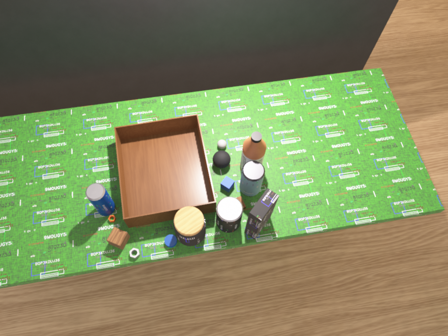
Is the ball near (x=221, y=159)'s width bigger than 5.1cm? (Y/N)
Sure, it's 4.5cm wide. N
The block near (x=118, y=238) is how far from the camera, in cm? about 90.7cm
